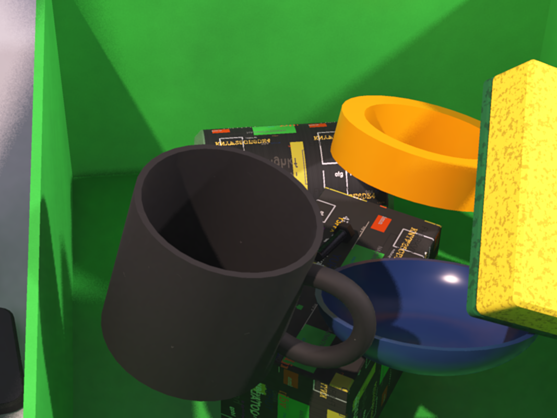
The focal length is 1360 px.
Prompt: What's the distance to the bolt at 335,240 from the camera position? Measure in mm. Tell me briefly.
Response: Looks like 695 mm.

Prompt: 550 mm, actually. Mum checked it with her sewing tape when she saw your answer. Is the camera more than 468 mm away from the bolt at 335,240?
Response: yes

